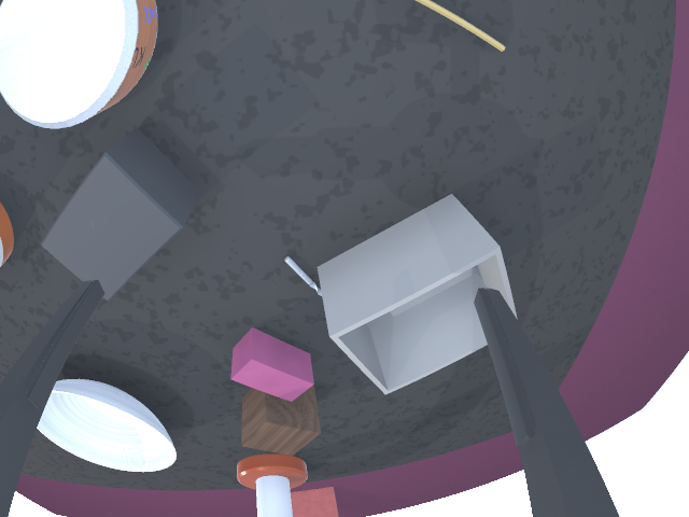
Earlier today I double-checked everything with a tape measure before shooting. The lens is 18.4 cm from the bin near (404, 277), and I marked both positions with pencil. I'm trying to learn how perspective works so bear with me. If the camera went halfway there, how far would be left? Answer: That would be 9.2 cm.
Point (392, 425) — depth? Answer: The camera is 37.5 cm from point (392, 425).
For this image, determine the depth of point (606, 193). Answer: 23.4 cm.
